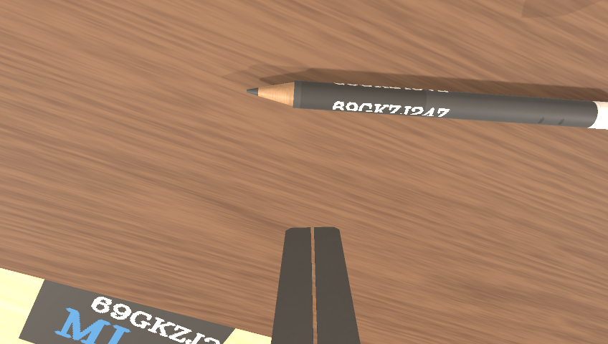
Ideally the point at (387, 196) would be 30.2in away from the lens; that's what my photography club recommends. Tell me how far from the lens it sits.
approximately 7in
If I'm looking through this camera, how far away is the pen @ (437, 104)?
approximately 5.8in
